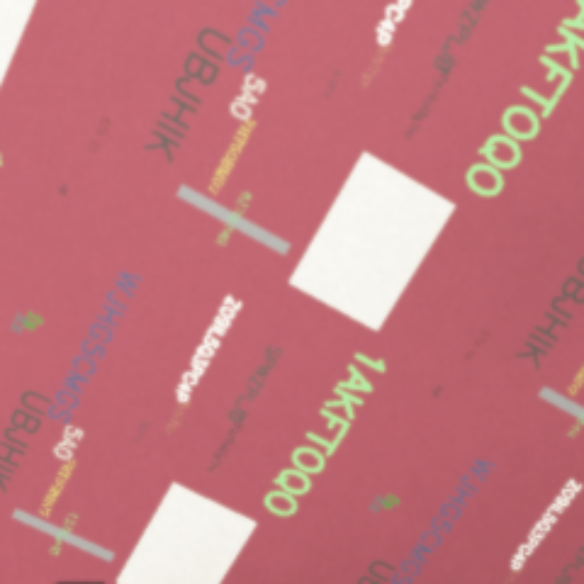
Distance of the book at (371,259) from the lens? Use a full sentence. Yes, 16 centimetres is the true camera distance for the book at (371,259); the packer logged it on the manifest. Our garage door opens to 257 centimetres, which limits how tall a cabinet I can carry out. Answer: Along the camera's viewing axis, the book at (371,259) is 16 centimetres out.
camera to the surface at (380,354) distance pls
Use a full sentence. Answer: Along the camera's viewing axis, the surface at (380,354) is 16.5 centimetres out.
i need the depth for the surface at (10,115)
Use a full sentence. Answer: Measured from the camera, the surface at (10,115) is 15.8 centimetres away.
